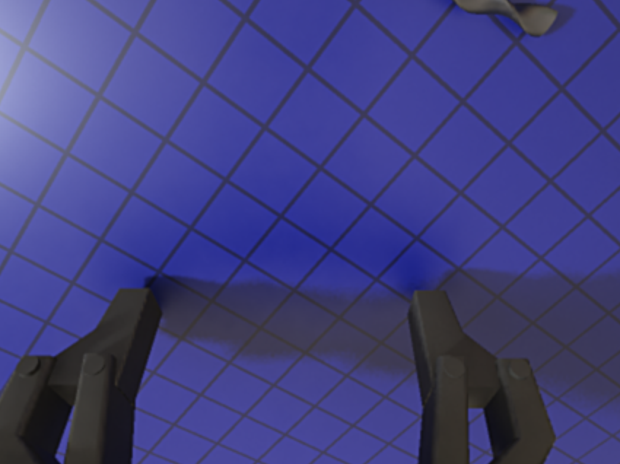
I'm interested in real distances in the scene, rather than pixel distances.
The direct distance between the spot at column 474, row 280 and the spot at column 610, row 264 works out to 1.6 inches.
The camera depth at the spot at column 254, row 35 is 3.6 inches.
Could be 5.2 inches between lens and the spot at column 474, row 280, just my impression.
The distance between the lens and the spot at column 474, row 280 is 4.9 inches.
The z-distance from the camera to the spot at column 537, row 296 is 5 inches.
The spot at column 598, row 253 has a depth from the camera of 4.7 inches.
